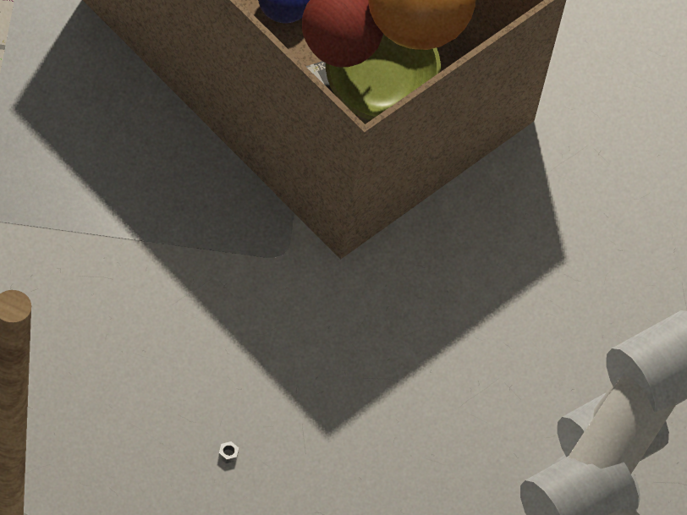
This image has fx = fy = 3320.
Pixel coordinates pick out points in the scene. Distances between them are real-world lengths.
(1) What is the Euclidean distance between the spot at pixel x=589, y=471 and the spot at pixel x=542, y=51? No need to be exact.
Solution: 0.4 metres.
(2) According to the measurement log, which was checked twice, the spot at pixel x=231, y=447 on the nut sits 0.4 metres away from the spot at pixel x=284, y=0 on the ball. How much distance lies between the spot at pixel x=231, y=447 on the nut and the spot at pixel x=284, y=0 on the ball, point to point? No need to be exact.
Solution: 0.4 metres.
